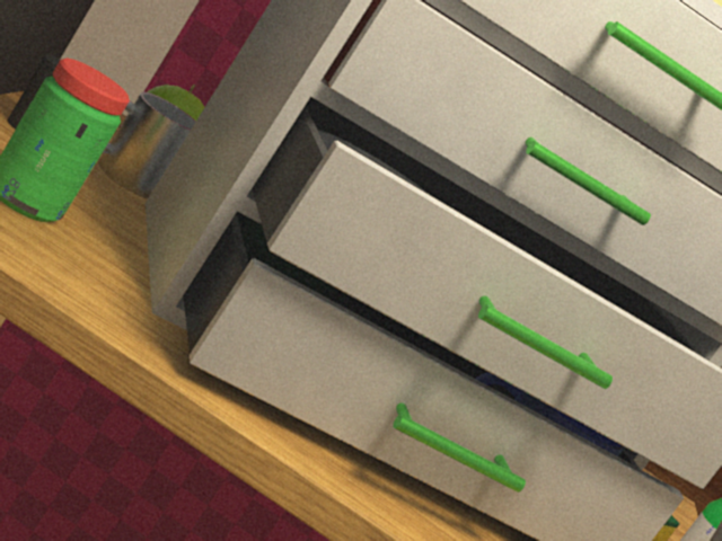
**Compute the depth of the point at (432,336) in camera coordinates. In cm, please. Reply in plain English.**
The depth of the point at (432,336) is 96.4cm.

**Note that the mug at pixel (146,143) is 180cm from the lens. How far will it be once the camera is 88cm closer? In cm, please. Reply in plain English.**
That would be 92cm.

